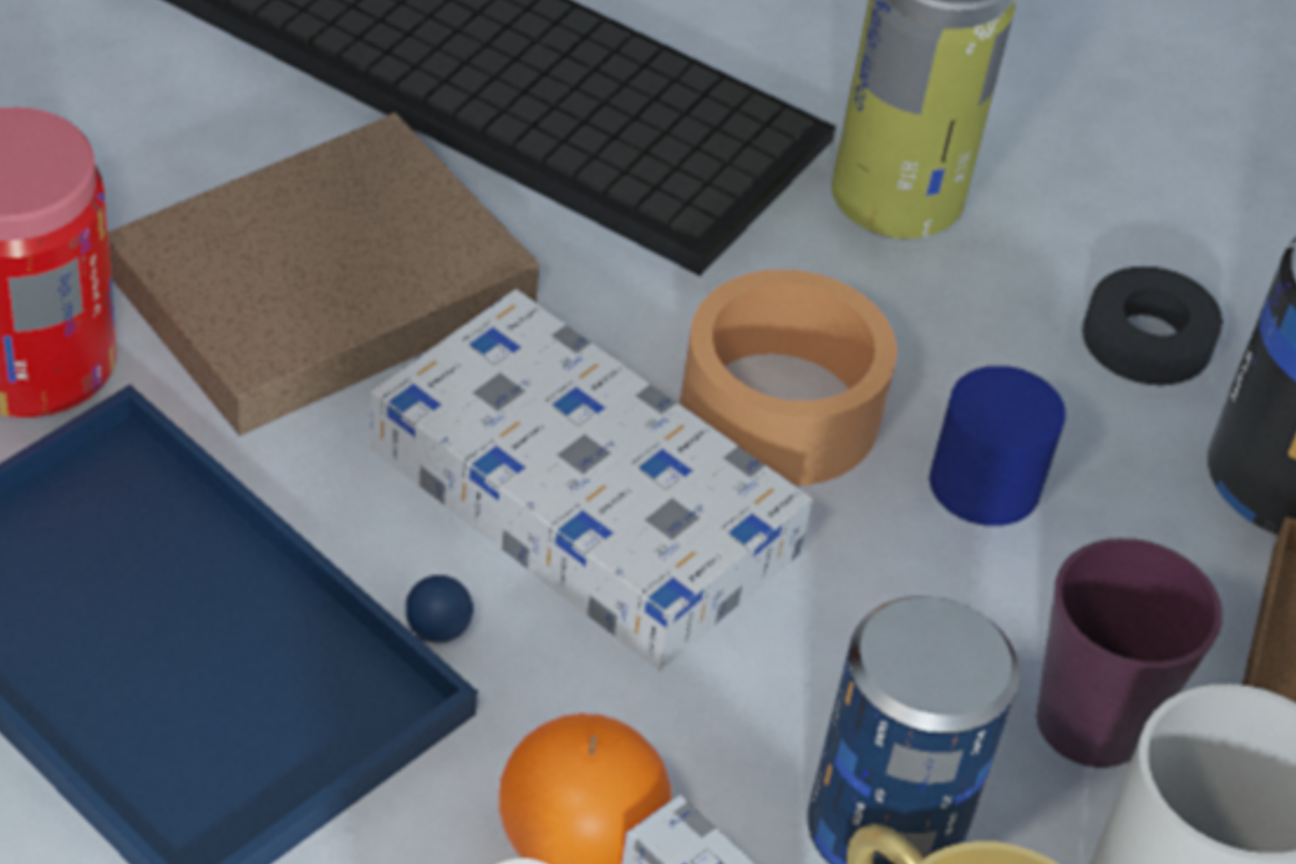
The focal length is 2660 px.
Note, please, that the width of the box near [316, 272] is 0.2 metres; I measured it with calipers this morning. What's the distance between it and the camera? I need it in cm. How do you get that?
Physical size ≈ 20.0 cm (given)
Edges: (162, 339), (475, 198)
Size in the image = √((475 - 162)² + (339 - 198)²) = 343 px
Distance = focal length · physical size / size in the image = 2660 · 20.0 / 343 = 155.1 cm
